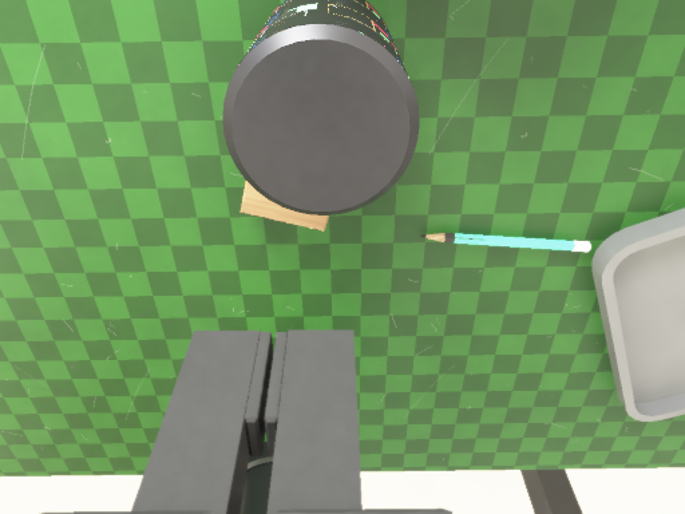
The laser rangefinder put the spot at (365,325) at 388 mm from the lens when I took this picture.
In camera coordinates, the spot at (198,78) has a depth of 282 mm.
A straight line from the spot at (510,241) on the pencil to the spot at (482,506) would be 1701 mm long.
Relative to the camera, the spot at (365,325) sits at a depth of 388 mm.
